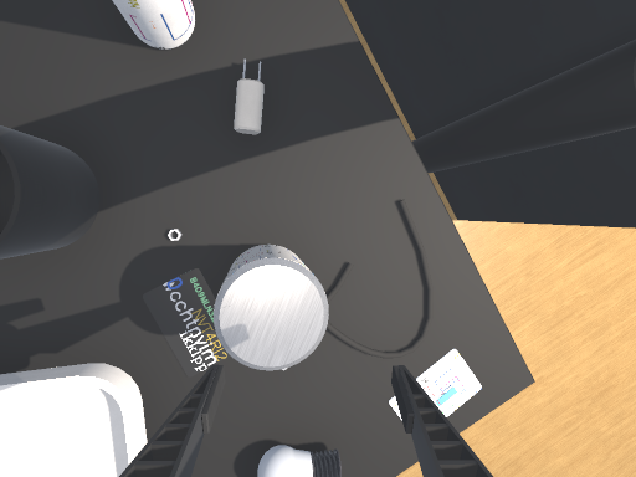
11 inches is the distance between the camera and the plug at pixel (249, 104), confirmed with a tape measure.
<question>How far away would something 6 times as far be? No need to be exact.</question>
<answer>66 inches</answer>
